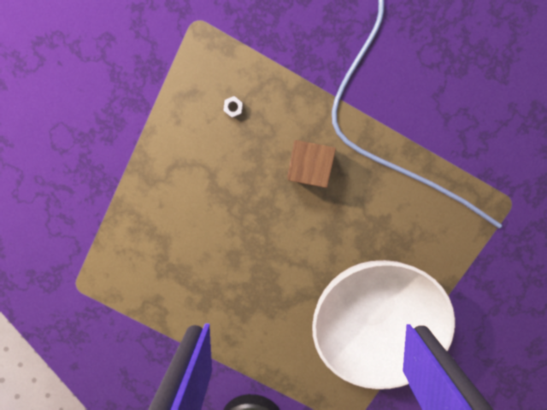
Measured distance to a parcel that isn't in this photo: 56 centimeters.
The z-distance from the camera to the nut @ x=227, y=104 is 36 centimeters.
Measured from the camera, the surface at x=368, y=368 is 39 centimeters away.
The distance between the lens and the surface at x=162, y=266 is 41 centimeters.
